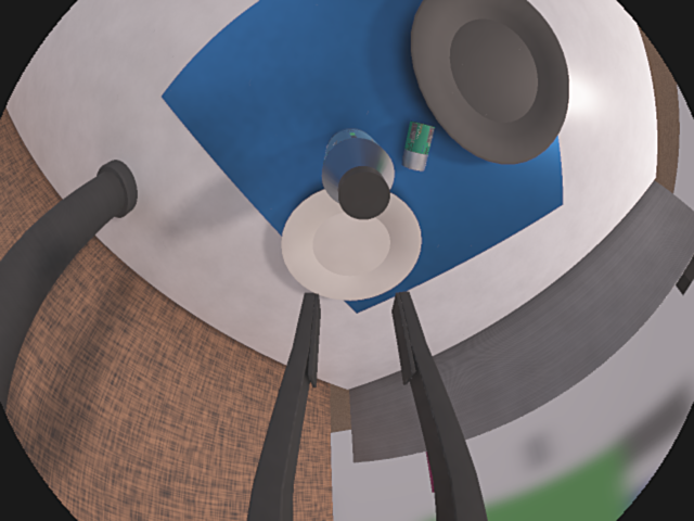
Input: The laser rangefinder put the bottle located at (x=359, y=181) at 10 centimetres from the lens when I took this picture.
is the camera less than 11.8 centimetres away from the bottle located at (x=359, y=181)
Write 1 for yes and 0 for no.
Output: 1
